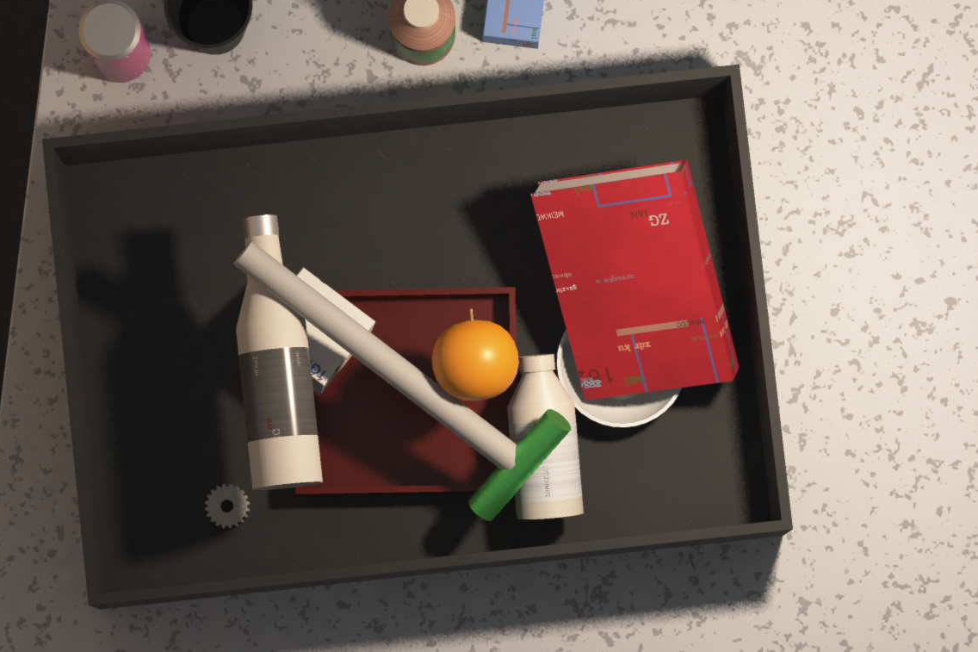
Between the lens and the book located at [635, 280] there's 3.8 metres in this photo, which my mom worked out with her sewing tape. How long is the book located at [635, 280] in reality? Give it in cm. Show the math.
Depth = 380.0 cm, as given
Edge pixels: (607, 171), (662, 389)
Apparent span = √((662 - 607)² + (389 - 171)²) = 225 px
Focal length ≈ 4460 px
True span = depth · apparent span / focal length = 380.0 · 225 / 4460 = 19.2 cm
